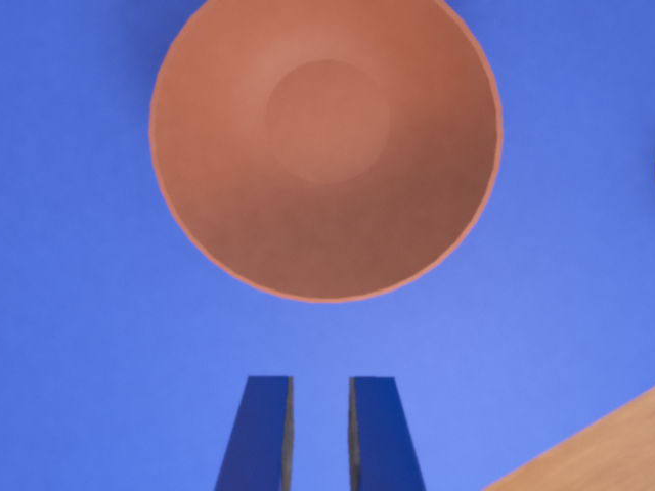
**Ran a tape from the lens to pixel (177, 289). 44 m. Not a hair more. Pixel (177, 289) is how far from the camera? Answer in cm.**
That 44 m doesn't fit this picture. I'd estimate 44.1 centimeters.

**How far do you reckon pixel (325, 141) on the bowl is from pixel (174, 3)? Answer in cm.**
12.2 centimeters

